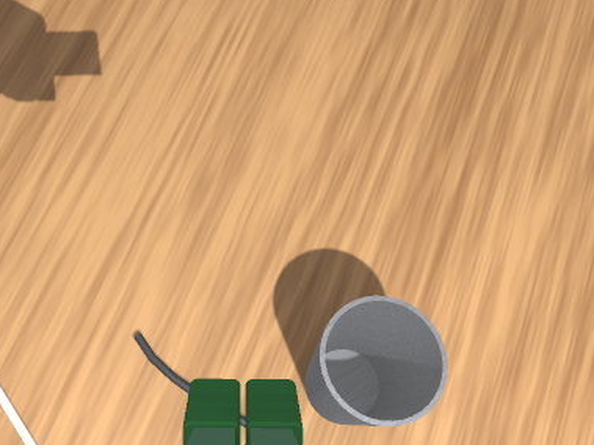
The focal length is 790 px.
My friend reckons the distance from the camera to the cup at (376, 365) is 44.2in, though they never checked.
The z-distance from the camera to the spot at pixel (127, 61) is 22.5in.
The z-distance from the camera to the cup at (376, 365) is 20.4in.
